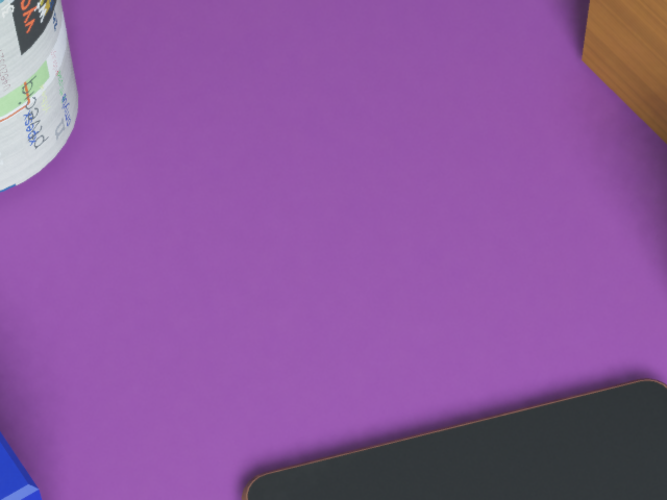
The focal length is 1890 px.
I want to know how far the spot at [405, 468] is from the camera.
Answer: 60.4 centimeters.
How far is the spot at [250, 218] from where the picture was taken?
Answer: 67.4 centimeters.
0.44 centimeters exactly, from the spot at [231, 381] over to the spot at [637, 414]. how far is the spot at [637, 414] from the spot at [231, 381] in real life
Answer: Roughly 13.5 centimeters. The 0.44 centimeters figure must have the wrong number or unit.
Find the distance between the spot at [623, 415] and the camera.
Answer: 61.4 centimeters.
